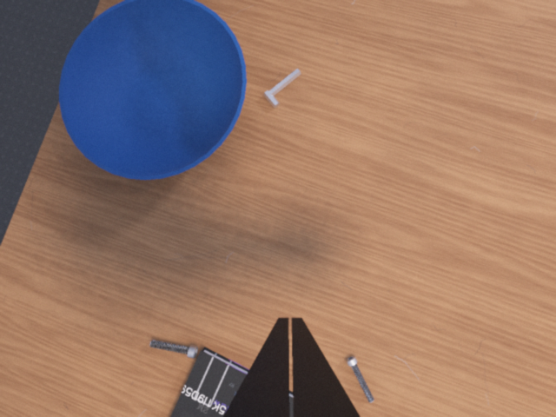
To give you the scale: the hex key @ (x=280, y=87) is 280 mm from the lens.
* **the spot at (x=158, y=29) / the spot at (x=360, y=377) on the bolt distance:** 323 mm
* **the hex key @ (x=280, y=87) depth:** 280 mm
